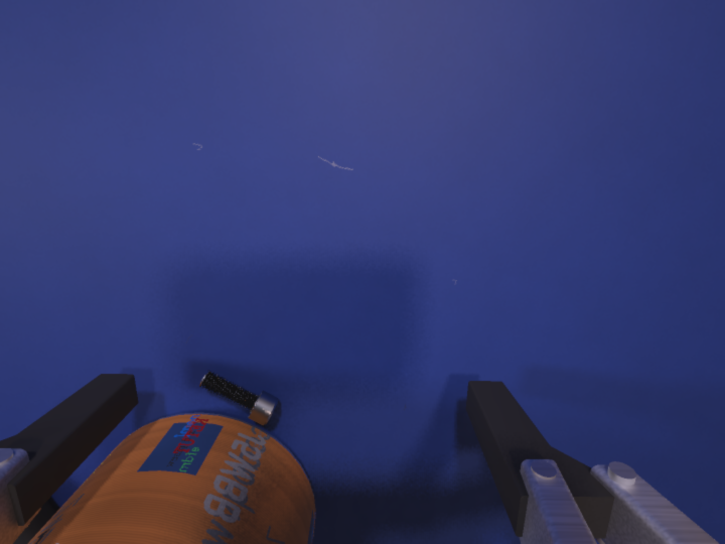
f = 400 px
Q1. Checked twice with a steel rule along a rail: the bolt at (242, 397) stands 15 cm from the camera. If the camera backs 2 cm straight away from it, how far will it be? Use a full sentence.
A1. Going by the figure you gave, it's 17 cm.

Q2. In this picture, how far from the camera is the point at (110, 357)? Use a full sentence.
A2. The point at (110, 357) is at a depth of 15.4 cm.

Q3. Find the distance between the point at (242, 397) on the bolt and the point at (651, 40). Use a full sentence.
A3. The straight-line distance between the point at (242, 397) on the bolt and the point at (651, 40) is 18.4 cm.

